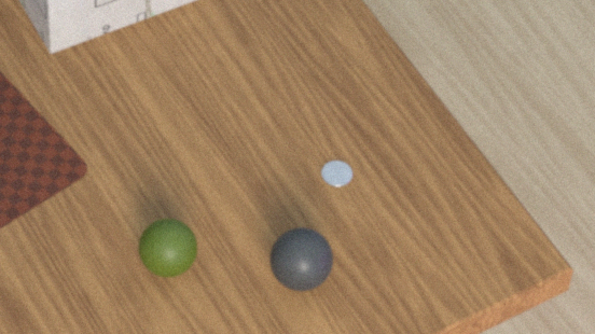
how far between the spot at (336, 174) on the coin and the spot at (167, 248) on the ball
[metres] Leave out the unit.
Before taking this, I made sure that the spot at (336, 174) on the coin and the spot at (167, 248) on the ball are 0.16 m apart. 0.16
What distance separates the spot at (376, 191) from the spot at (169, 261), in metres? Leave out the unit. 0.18
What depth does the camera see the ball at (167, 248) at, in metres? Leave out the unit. 1.7
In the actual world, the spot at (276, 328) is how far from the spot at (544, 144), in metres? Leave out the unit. 1.28
